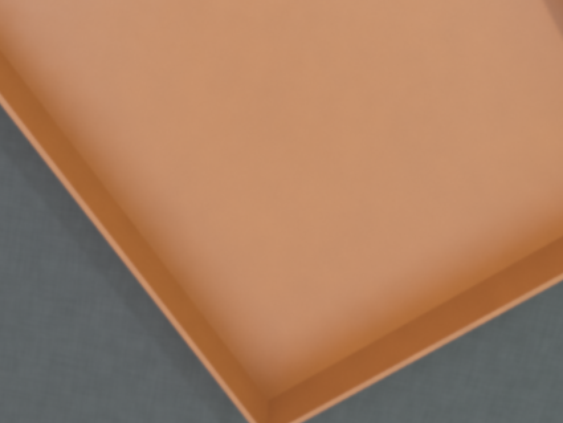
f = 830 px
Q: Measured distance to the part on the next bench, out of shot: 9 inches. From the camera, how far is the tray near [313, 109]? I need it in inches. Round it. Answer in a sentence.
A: Relative to the camera, the tray near [313, 109] sits at a depth of 16 inches.
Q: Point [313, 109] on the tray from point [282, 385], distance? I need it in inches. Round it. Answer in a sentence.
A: Going straight from point [313, 109] on the tray to point [282, 385] covers 6 inches.
